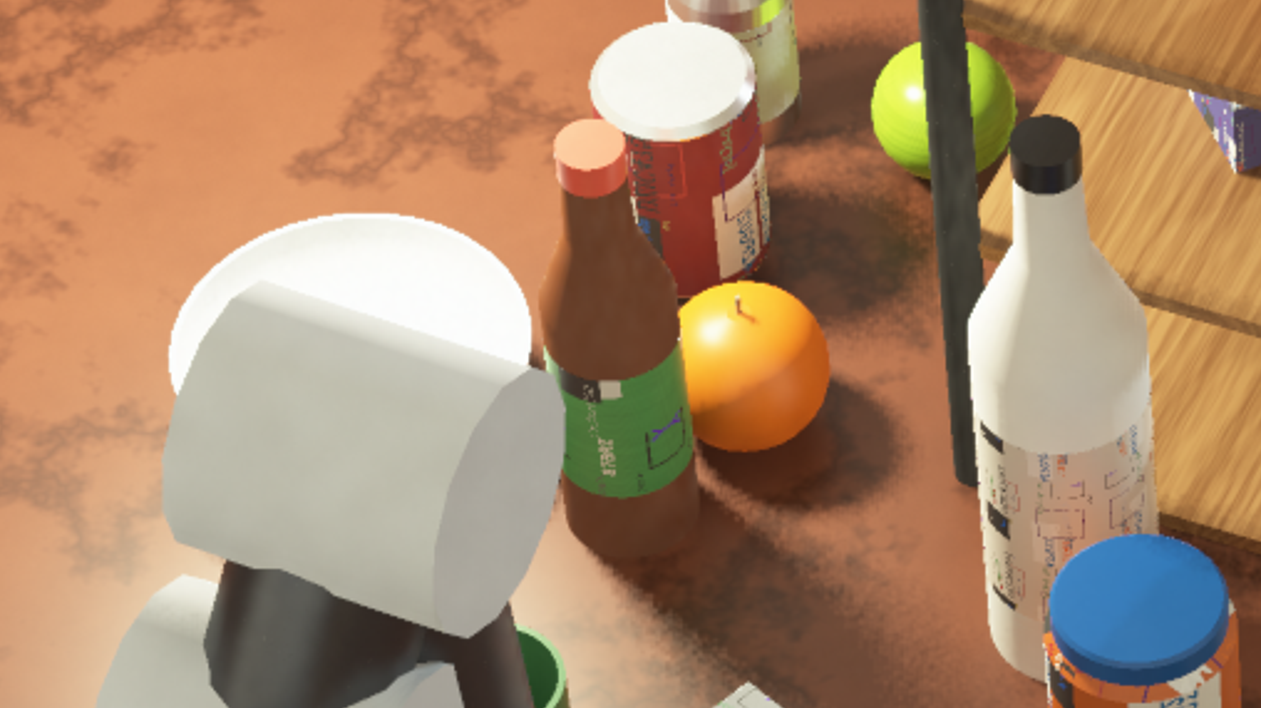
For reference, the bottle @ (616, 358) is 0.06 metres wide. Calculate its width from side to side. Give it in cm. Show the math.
True span = 6.0 cm (from the question)
No estimate is needed, so the answer is 6.0 cm.
